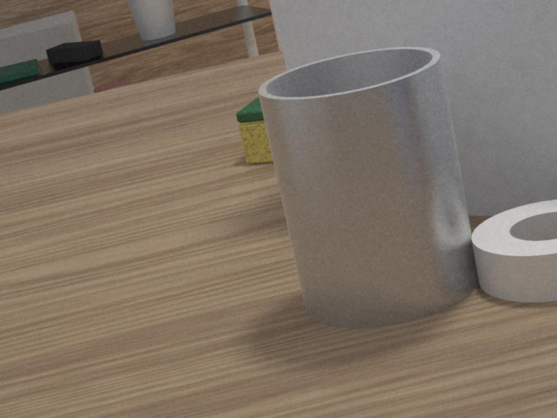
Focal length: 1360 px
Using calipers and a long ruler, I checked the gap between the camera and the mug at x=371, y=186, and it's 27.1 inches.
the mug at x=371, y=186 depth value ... 27.1 inches
